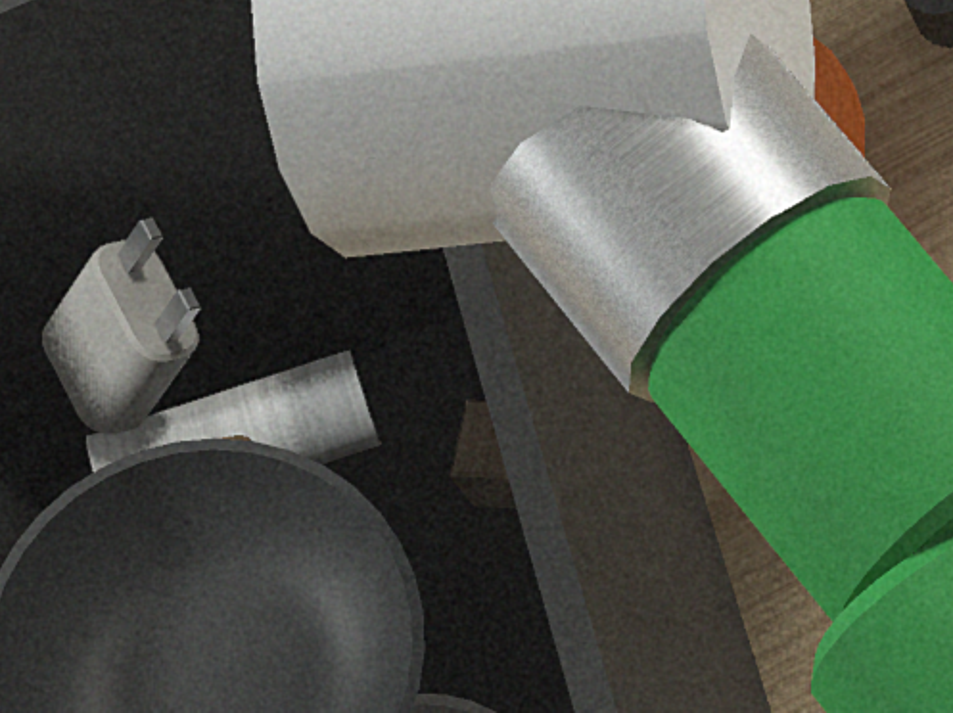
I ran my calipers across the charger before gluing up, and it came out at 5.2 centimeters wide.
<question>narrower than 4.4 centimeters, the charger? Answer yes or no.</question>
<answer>No</answer>
